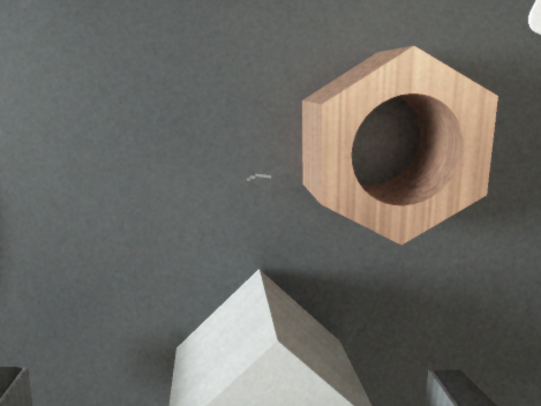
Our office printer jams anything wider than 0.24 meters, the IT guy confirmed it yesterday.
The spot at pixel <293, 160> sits 0.1 meters from the camera.
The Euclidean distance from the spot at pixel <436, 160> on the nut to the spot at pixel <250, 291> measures 0.05 meters.
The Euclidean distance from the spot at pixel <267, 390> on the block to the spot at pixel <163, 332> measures 0.04 meters.
